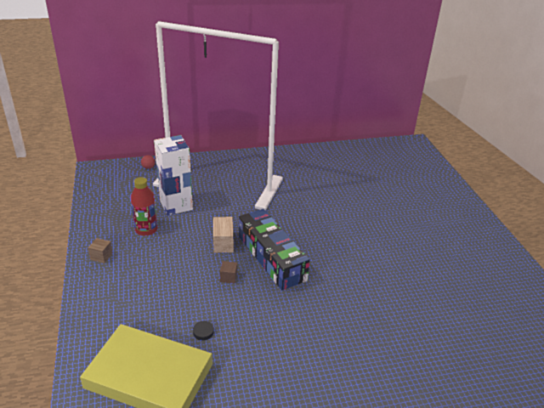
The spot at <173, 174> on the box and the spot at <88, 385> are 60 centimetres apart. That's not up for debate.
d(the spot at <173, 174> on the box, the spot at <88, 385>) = 60 centimetres
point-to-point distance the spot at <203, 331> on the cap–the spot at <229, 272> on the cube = 17 centimetres
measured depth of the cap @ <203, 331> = 122 centimetres
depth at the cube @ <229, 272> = 134 centimetres
